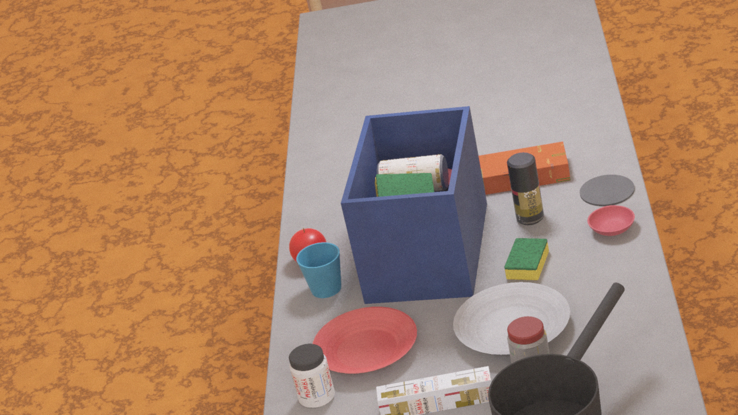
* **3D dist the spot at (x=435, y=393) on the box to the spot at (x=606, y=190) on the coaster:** 0.67 m
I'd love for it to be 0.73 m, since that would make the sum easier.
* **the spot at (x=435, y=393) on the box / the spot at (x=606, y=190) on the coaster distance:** 0.67 m
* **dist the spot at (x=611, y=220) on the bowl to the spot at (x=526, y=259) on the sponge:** 0.2 m
